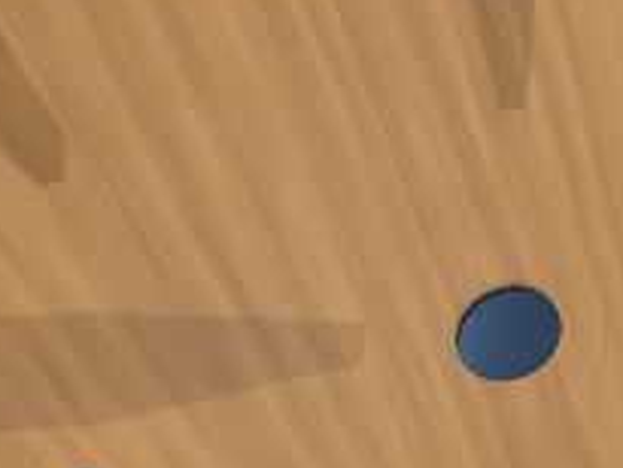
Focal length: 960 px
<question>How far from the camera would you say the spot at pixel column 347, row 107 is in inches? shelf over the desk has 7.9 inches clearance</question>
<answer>7.1</answer>
